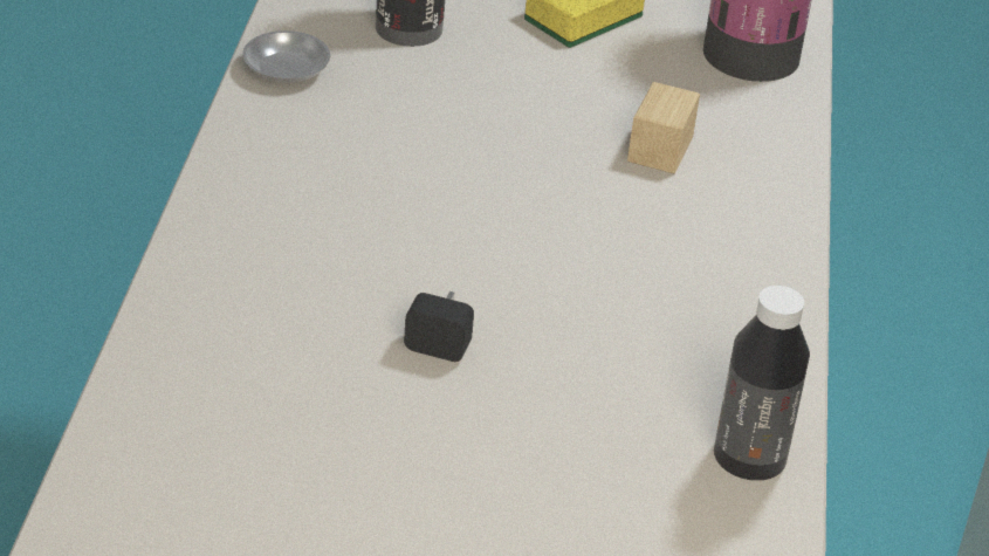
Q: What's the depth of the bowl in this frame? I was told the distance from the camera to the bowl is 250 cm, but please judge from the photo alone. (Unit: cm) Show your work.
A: Actual span ≈ 7.5 cm
Edges: (244, 56), (329, 56)
Apparent span = 329 - 244 = 85 px
Focal length ≈ 2100 px
Depth = focal length * actual span / apparent span = 2100 * 7.5 / 85 = 185.3 cm
